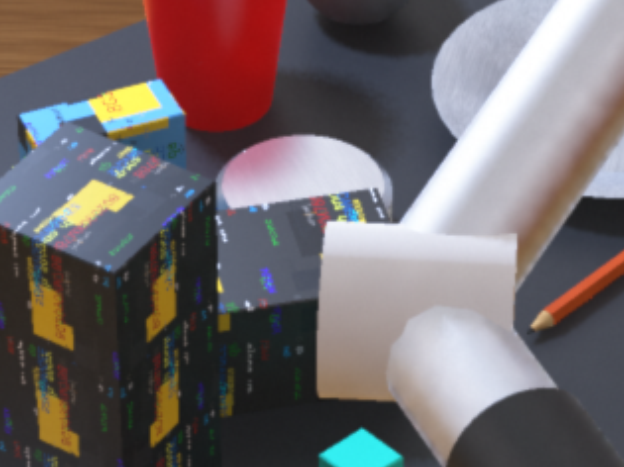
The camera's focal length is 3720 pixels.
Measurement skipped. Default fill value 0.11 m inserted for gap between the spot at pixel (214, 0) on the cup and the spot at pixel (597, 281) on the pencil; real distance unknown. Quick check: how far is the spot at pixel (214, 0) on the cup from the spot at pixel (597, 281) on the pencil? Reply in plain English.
Measured point to point, the spot at pixel (214, 0) on the cup and the spot at pixel (597, 281) on the pencil are 0.23 m apart.
